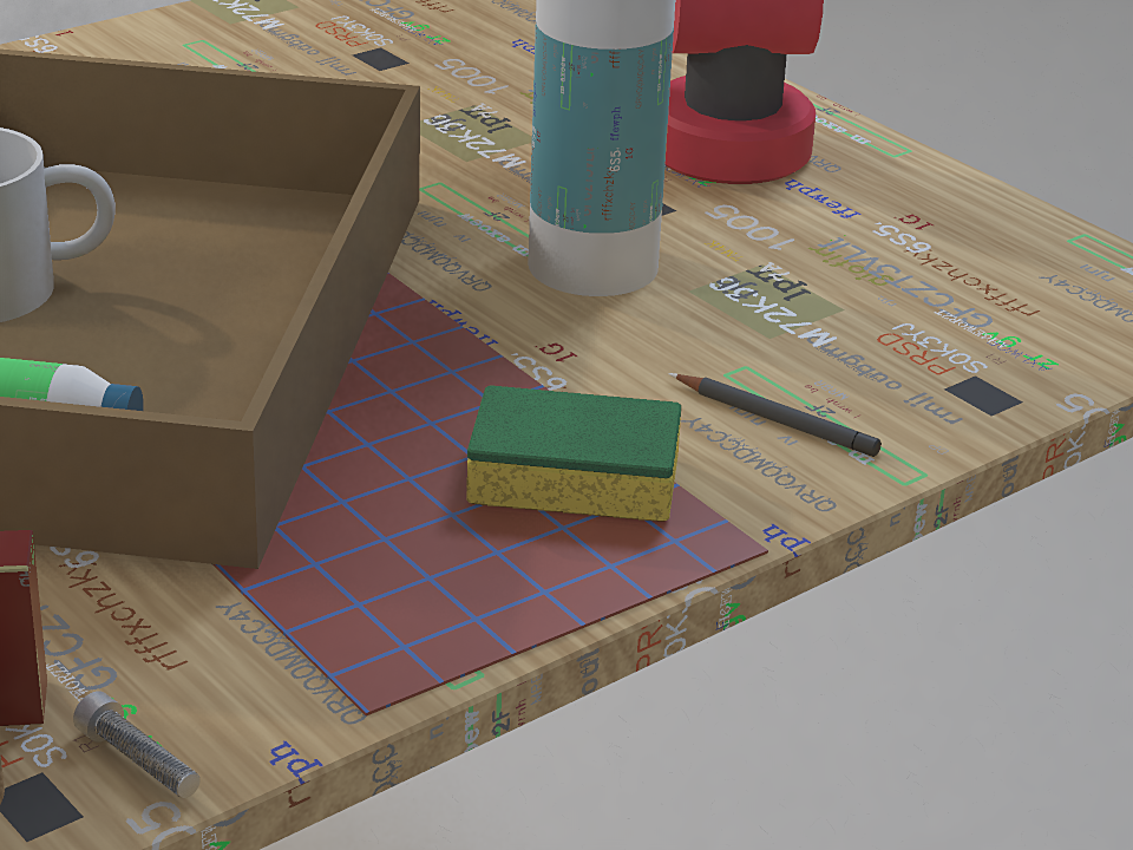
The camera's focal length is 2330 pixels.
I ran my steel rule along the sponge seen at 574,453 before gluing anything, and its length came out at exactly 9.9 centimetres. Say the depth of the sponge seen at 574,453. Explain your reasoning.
Actual size ≈ 9.9 cm (from the question)
Edges: (470, 443), (676, 462)
Apparent size = √((676 − 470)² + (462 − 443)²) = 207 px
Depth = focal length × actual size ÷ apparent size = 2330 × 9.9 ÷ 207 = 111.4 cm
